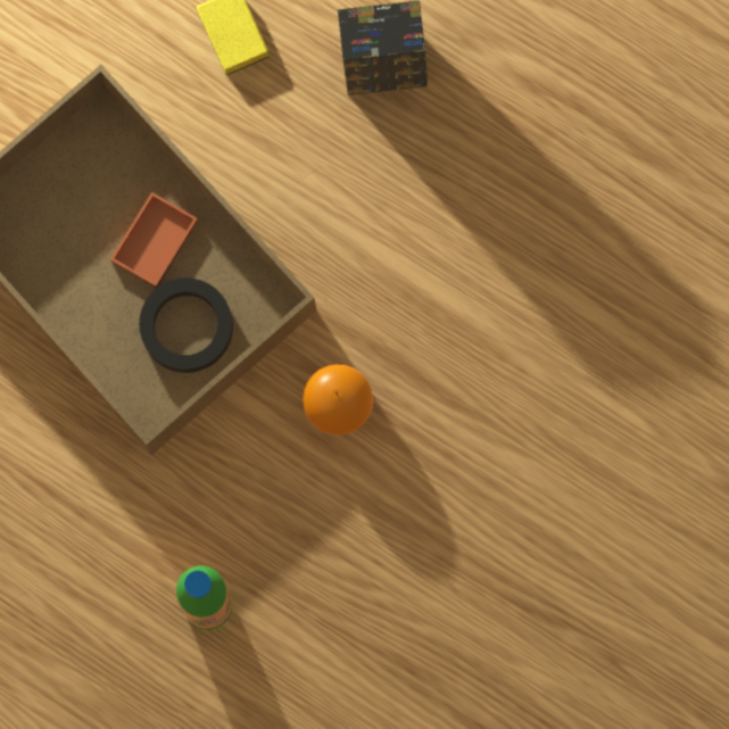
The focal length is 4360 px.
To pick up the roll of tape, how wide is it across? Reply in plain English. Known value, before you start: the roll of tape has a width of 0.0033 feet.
Roughly 0.4 feet. The 0.0033 feet figure must have the wrong number or unit.
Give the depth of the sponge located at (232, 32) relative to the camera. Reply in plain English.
I'd say 17.1 feet.
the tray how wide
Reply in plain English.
Maybe 0.2 feet.
